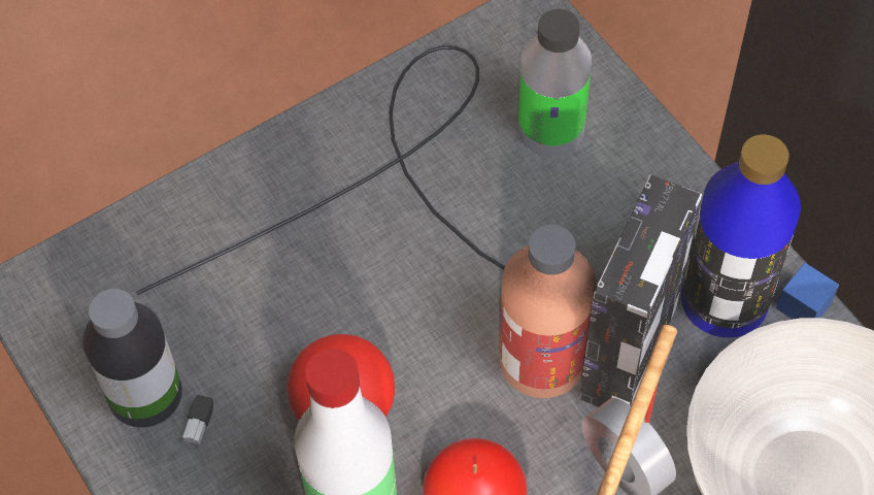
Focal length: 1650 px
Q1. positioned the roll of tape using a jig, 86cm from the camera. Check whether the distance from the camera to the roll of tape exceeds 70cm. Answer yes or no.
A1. Yes

